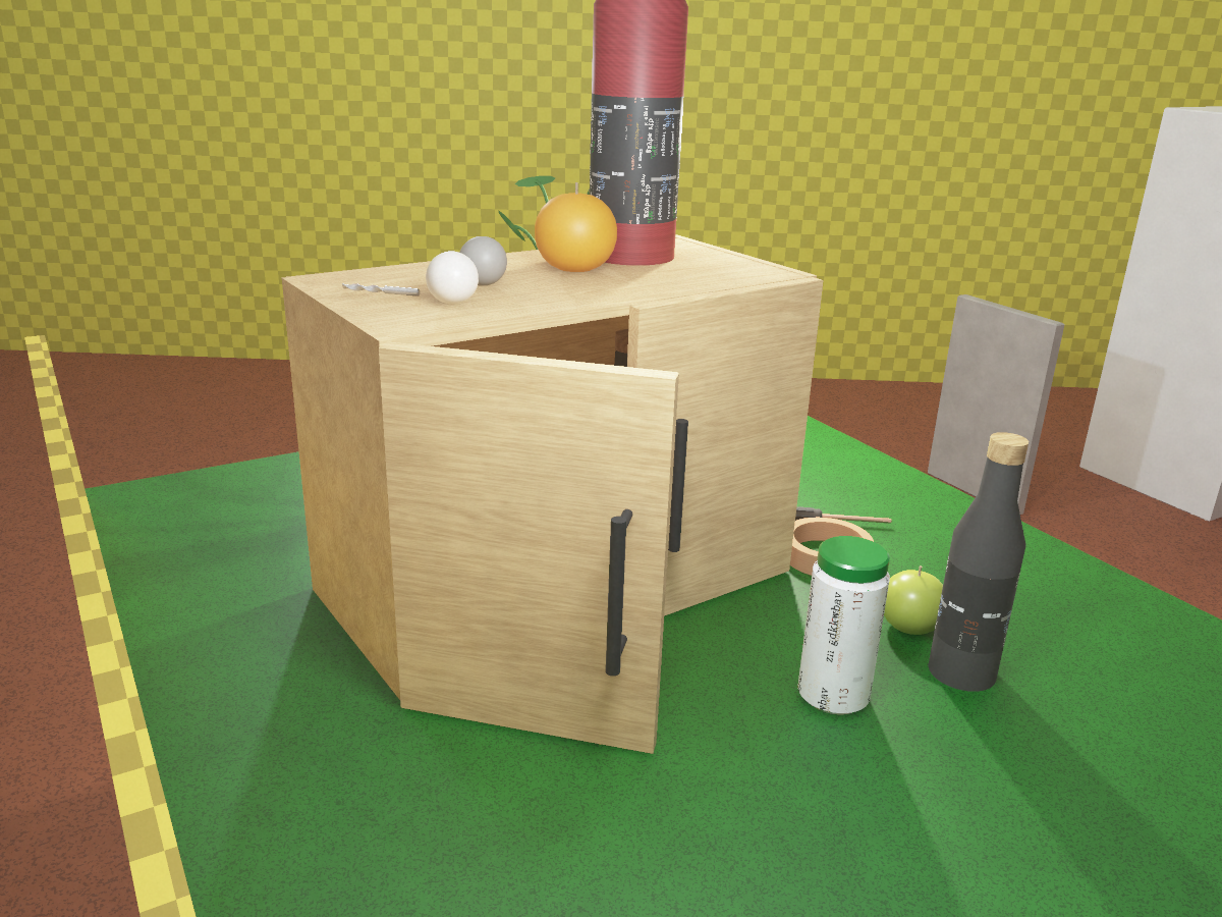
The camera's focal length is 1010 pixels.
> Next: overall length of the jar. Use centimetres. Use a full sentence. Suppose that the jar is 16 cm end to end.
The true length of the jar, not its pixel size, is 16 cm.
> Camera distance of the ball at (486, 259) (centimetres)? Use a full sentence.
The camera is separated from the ball at (486, 259) by 92 cm.
